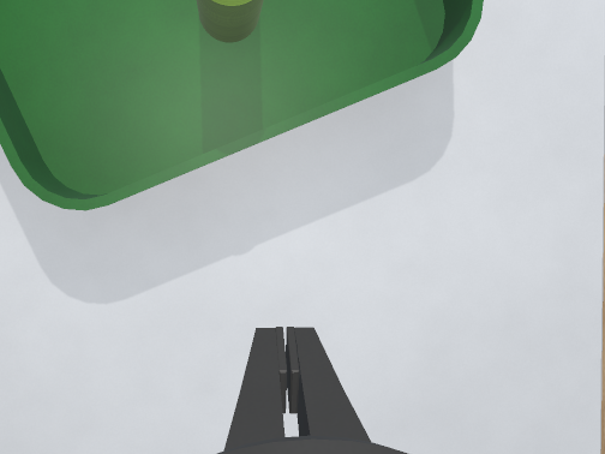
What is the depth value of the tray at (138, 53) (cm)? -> about 21.8 centimetres
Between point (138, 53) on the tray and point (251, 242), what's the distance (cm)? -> about 9.2 centimetres
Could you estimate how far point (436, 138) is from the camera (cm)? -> about 24.5 centimetres
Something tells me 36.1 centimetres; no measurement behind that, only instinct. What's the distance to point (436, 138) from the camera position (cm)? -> about 24.5 centimetres
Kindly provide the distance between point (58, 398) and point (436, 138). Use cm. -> about 20.6 centimetres
